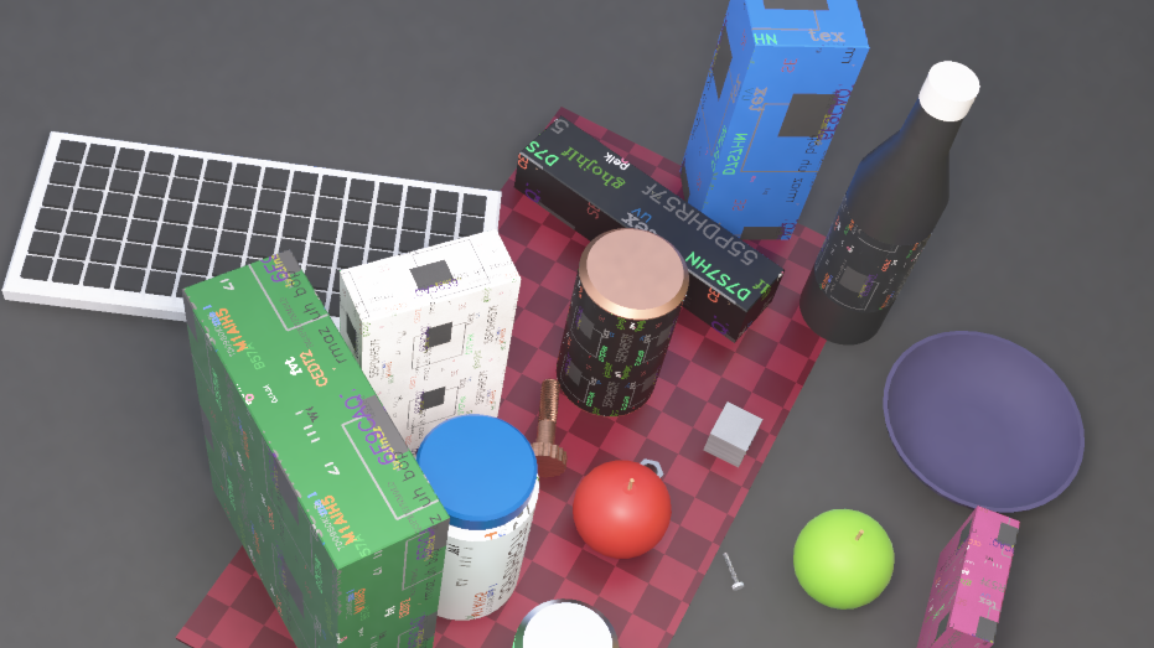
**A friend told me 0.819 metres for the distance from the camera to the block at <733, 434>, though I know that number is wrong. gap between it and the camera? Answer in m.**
0.969

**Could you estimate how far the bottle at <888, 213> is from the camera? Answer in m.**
0.927

